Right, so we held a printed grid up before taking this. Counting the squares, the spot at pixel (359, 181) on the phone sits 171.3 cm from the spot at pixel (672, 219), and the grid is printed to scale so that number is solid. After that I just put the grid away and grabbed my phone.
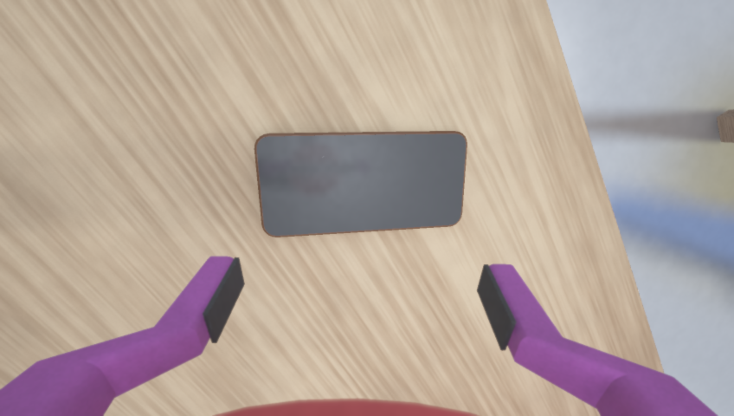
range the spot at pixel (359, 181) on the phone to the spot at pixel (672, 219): 171.3 cm
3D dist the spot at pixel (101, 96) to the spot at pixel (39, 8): 5.3 cm
